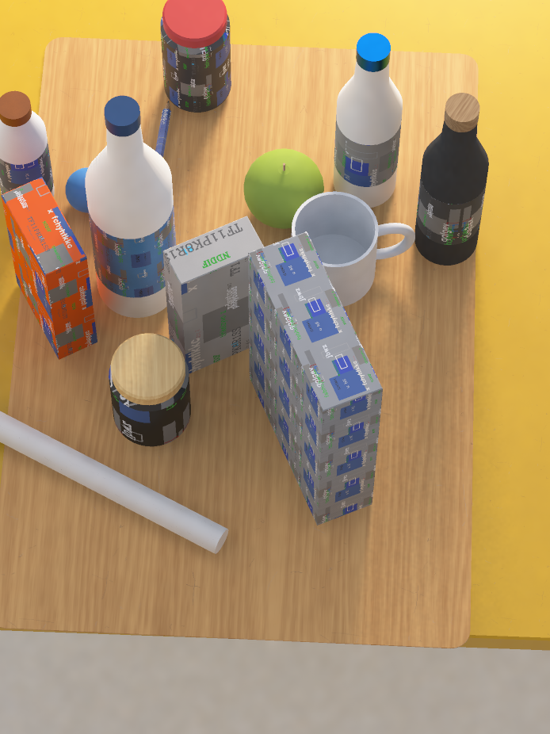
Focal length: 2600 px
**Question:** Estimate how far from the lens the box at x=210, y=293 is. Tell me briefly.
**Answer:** About 2.27 metres from the camera.

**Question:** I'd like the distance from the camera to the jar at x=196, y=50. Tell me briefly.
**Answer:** 2.42 metres, roughly.

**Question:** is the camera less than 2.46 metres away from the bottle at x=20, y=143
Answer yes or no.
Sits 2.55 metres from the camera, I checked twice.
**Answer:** No.

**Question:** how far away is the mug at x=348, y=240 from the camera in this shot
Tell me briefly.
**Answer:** 2.65 metres.

